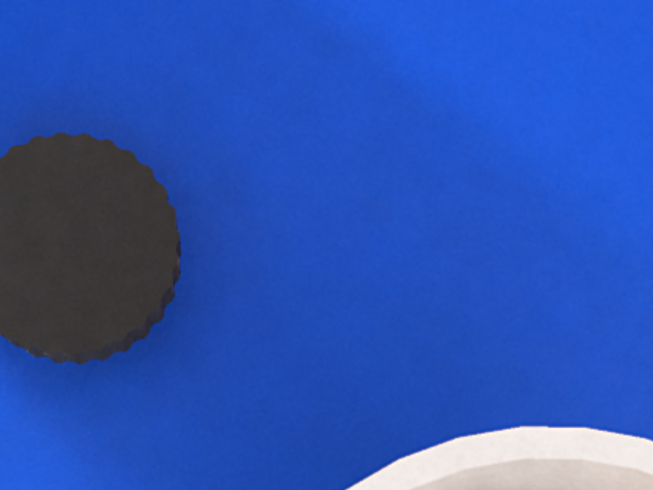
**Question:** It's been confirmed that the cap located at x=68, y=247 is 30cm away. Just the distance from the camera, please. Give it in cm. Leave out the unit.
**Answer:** 30

